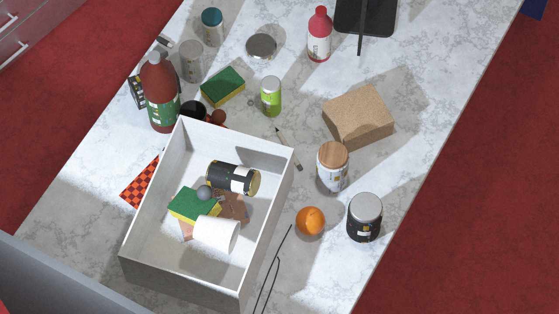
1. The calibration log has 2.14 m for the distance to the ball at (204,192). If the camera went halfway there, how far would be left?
1.07 m
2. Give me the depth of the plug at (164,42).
2.42 m
